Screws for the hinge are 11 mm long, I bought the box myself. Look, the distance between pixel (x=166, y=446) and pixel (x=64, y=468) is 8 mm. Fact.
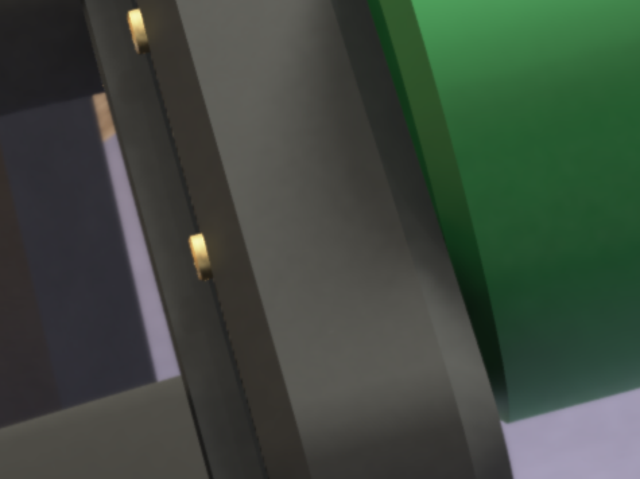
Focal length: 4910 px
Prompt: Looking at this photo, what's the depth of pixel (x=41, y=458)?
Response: Roughly 373 mm.

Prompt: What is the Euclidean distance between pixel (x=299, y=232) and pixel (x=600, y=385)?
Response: Roughly 29 mm.

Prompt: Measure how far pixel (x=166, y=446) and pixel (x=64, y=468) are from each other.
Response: 8 mm.

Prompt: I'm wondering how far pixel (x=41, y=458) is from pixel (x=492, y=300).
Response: Roughly 37 mm.

